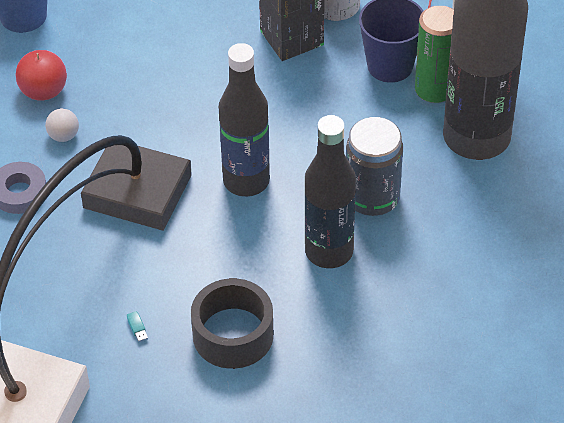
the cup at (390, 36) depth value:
7.9 feet
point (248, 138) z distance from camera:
7.2 feet
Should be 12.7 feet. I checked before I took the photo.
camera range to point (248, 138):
12.7 feet
